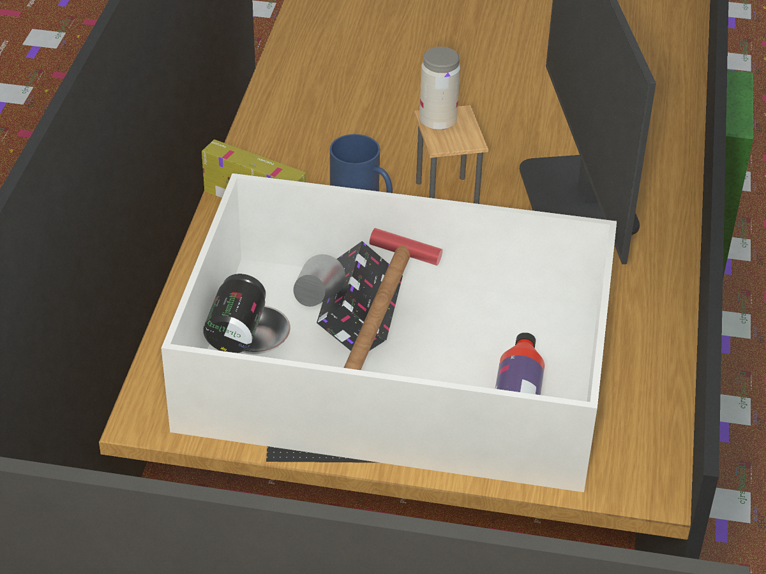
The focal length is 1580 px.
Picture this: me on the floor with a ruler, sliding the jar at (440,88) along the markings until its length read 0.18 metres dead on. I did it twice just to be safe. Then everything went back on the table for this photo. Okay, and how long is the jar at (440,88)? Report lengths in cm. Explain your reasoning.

Actual size = 18.0 cm (as stated)
No estimate is needed, so the answer is 18.0 cm.
